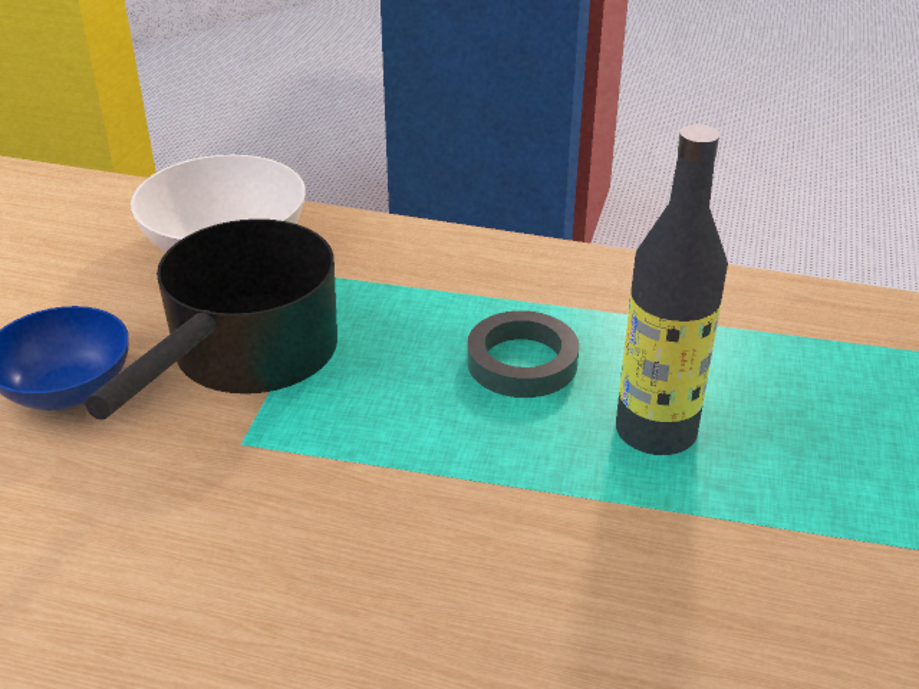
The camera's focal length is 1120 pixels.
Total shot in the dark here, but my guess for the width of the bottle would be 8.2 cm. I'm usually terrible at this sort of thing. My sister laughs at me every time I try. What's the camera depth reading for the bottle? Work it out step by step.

Physical size: about 7.2 cm
Edge pixels: (633, 284), (721, 295)
Size in pixels = sqrt((721 - 633)^2 + (295 - 284)^2) = 89 px
Distance from the camera = focal length * physical size / size in pixels = 1120 * 7.2 / 89 = 90.6 cm
